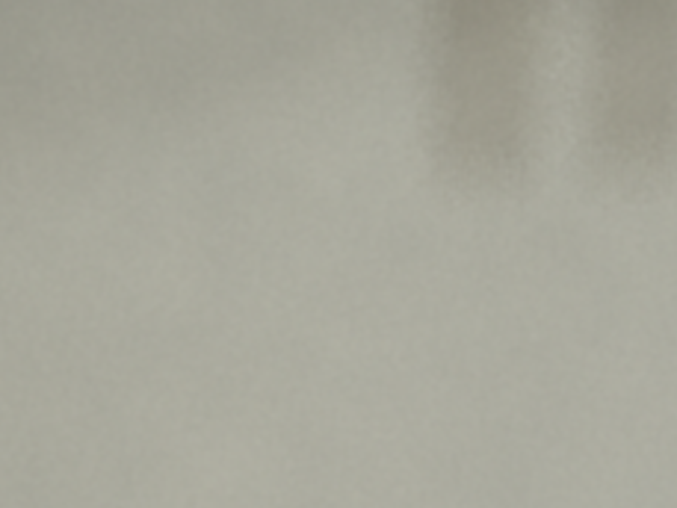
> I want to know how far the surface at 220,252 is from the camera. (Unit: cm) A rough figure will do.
Looks like 13 centimeters.
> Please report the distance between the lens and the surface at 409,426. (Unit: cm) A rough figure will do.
The camera is 13 centimeters from the surface at 409,426.
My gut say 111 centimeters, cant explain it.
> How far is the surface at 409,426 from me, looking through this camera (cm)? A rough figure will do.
Looks like 13 centimeters.
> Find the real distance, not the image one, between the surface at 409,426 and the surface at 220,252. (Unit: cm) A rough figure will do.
Estimated: 3 centimeters.
